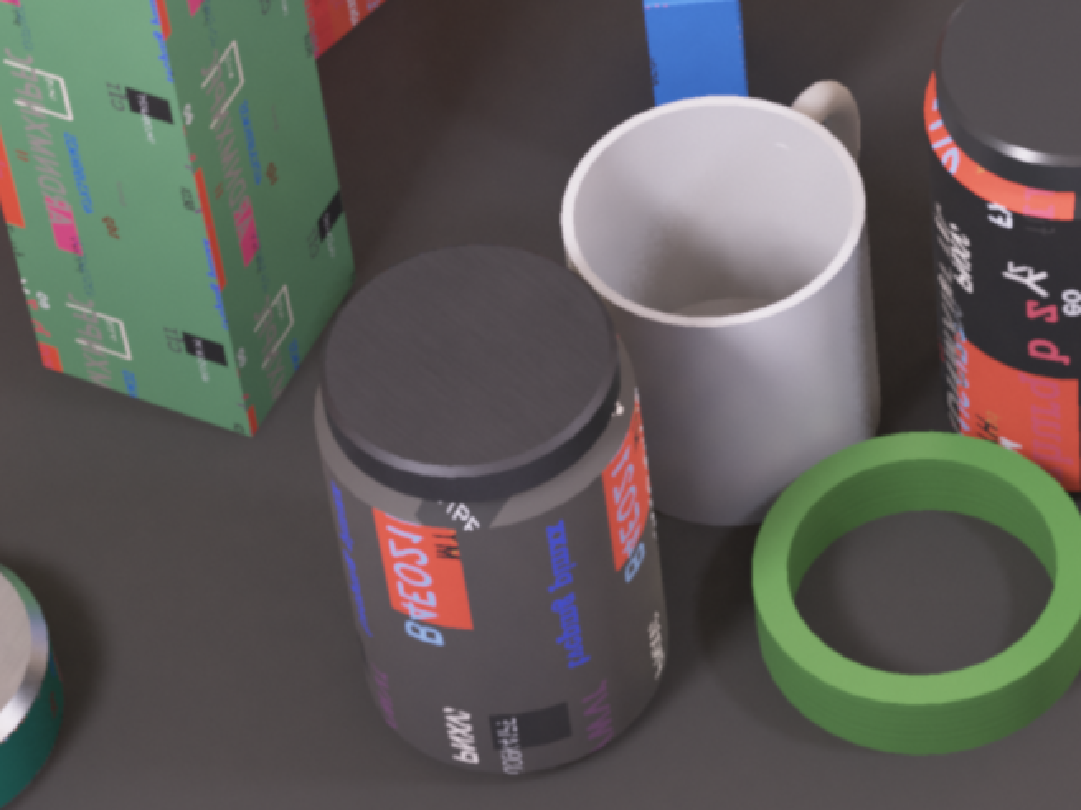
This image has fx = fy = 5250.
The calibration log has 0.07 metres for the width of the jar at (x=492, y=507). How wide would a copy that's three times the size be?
0.21 metres
